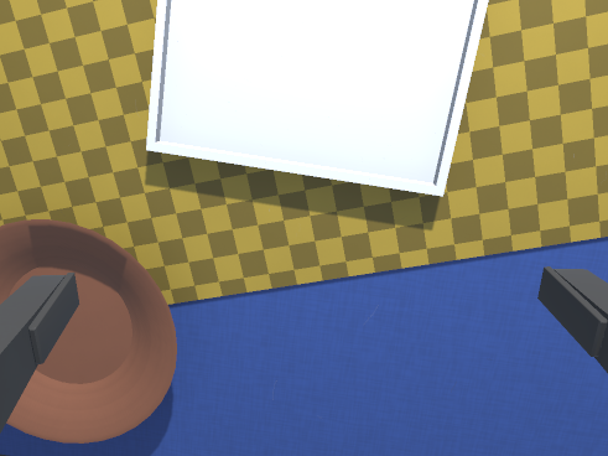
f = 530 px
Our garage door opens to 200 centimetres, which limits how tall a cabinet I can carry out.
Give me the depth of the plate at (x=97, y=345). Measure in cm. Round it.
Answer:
34
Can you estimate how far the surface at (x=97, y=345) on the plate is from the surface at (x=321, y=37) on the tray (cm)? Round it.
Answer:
23
